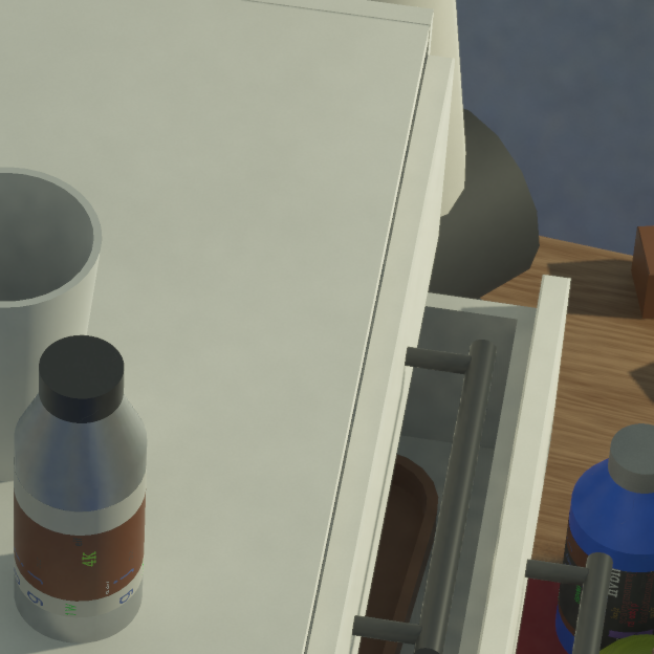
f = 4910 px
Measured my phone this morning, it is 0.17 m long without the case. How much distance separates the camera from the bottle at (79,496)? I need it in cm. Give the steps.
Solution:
Actual size ≈ 4.7 cm
Edges: (14, 489), (145, 489)
Size in the image = 145 − 14 = 131 px
Depth = focal length × actual size / size in the image = 4910 × 4.7 / 131 = 176.2 cm
